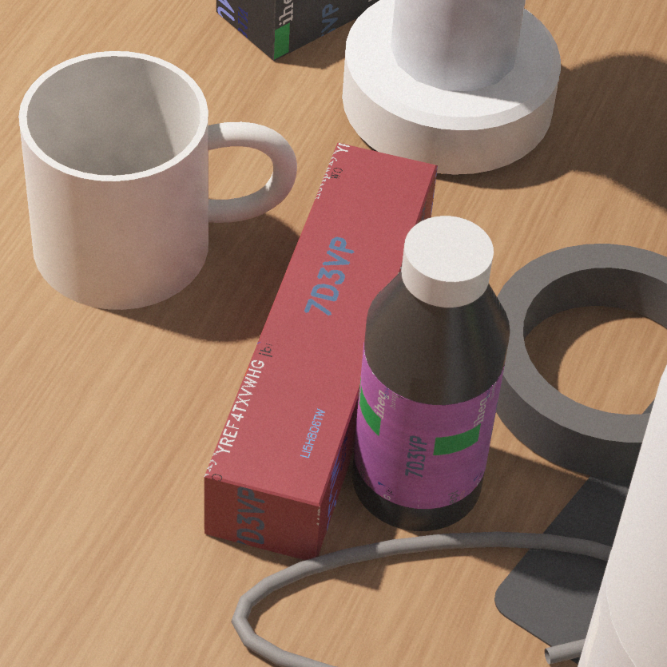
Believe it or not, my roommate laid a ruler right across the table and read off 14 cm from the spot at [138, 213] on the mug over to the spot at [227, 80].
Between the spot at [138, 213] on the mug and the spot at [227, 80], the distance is 14 cm.
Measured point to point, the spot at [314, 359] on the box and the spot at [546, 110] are 17.3 cm apart.
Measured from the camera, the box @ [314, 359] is 65.5 cm away.
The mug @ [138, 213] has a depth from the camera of 67.3 cm.
